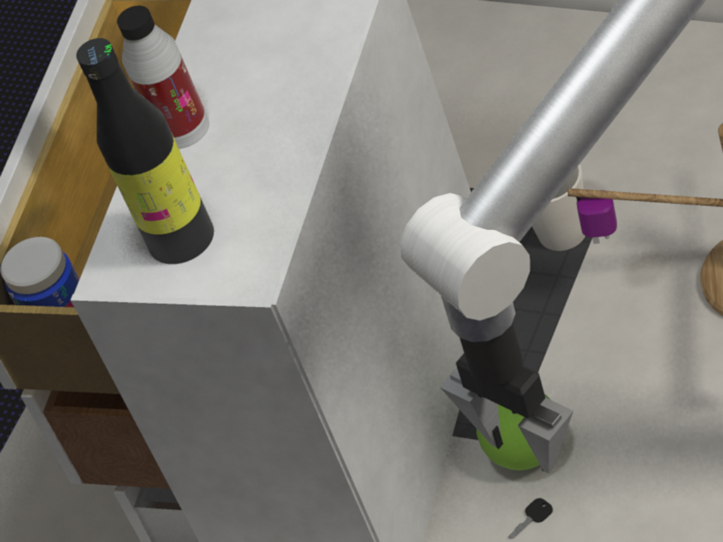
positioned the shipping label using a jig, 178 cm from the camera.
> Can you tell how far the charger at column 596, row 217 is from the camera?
Roughly 253 cm.
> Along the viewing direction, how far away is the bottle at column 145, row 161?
Roughly 211 cm.
